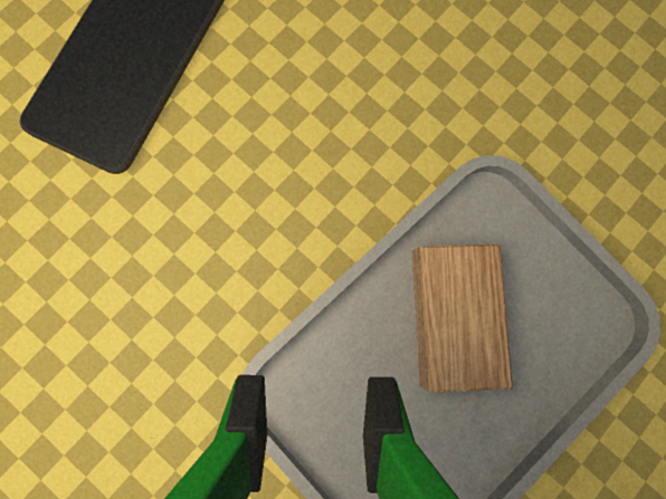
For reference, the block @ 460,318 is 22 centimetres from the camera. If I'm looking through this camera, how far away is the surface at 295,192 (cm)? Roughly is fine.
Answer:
Approximately 25 centimetres
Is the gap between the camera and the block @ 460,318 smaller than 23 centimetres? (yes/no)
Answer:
Yes
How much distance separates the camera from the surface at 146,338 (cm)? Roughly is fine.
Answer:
Approximately 23 centimetres
